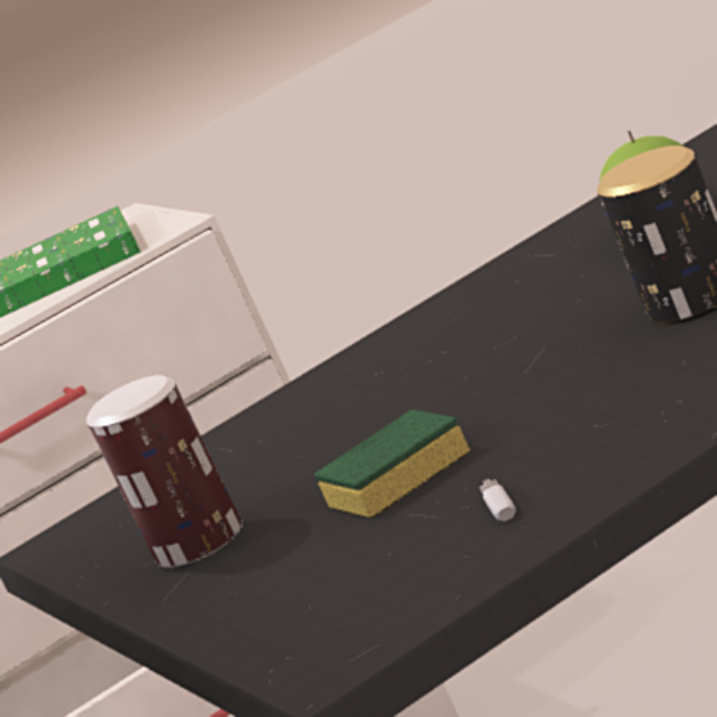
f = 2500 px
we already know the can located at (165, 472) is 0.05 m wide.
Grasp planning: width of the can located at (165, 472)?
That's given as 0.05 m.
